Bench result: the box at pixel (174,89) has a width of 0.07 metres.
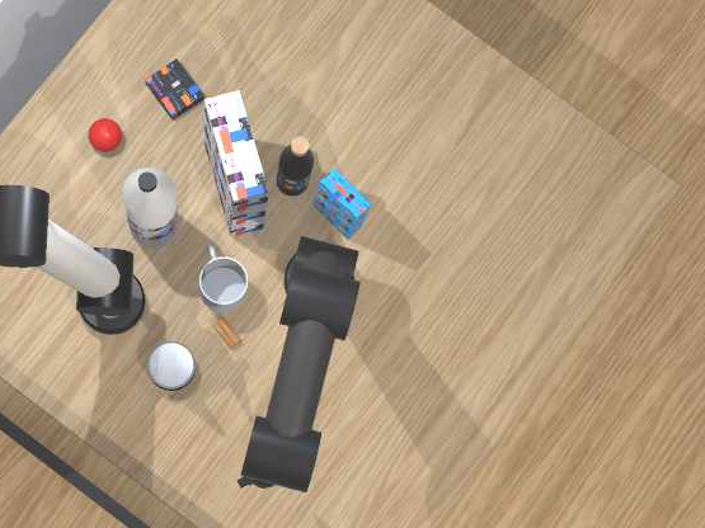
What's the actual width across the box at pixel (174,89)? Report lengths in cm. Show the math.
True span = 7.0 cm (your figure)
No estimate is needed, so the answer is 7.0 cm.
